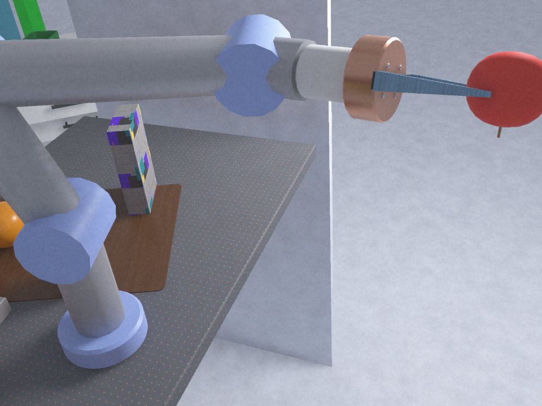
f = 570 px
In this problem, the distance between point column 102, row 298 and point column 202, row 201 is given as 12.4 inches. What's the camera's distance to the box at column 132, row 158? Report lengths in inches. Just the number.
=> 33
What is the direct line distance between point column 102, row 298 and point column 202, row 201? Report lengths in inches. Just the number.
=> 12.4
